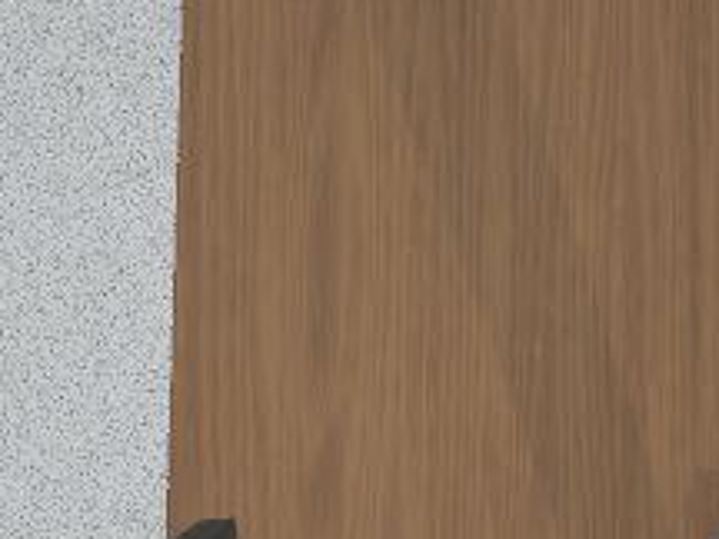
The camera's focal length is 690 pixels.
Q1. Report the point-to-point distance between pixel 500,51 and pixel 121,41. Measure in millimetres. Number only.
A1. 1139

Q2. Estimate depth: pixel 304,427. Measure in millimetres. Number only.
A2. 368

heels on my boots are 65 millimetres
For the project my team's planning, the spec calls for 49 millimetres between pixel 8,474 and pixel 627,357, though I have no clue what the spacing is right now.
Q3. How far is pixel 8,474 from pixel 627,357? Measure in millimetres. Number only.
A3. 1178

